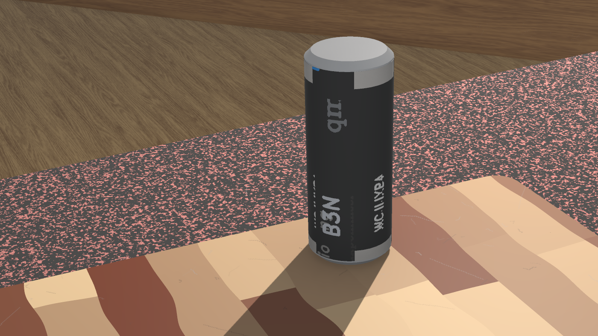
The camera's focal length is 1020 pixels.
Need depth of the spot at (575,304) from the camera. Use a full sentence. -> The z-distance from the camera to the spot at (575,304) is 23.1 in.
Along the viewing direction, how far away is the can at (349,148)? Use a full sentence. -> The can at (349,148) sits 23.5 in from the camera.
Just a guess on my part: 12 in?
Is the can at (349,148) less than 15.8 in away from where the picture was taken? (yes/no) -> No.
